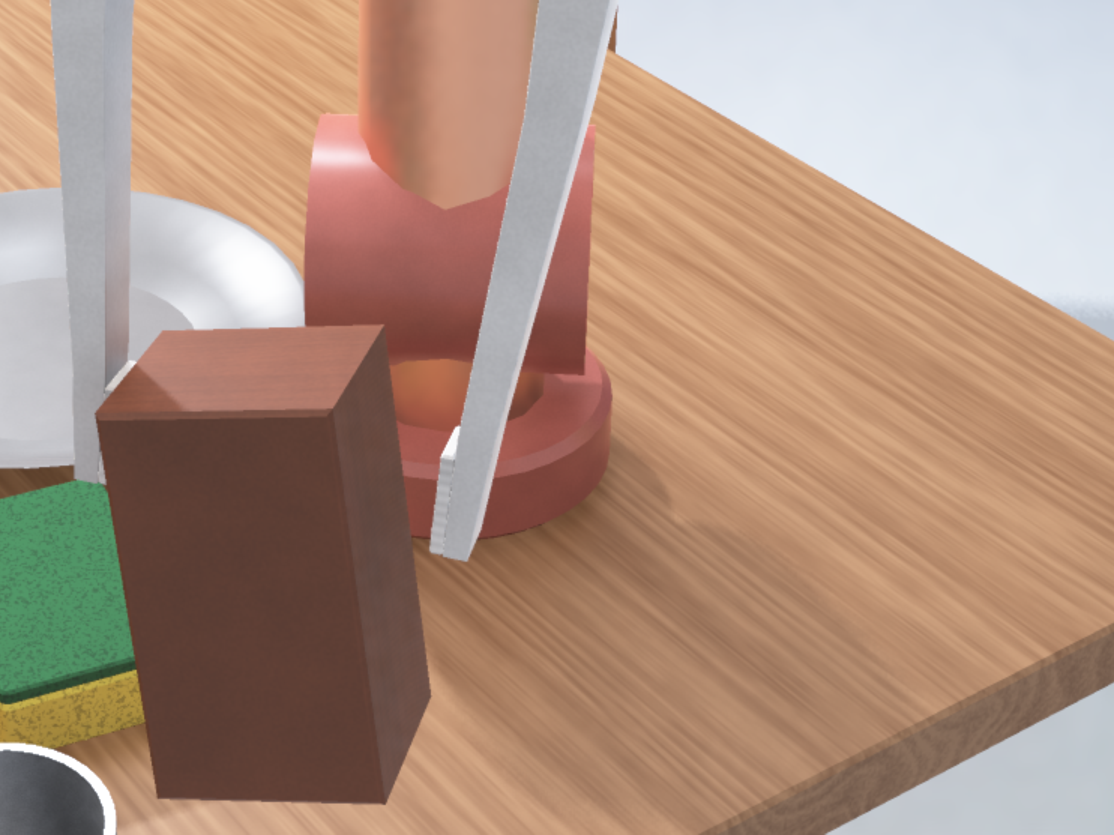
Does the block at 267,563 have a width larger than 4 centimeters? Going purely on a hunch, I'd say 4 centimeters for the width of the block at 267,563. Yep.
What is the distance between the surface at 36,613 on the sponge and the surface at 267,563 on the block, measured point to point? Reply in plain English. In the real scene, the surface at 36,613 on the sponge and the surface at 267,563 on the block are separated by 48 centimeters, point to point.
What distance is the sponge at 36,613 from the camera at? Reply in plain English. The depth of the sponge at 36,613 is 92 centimeters.
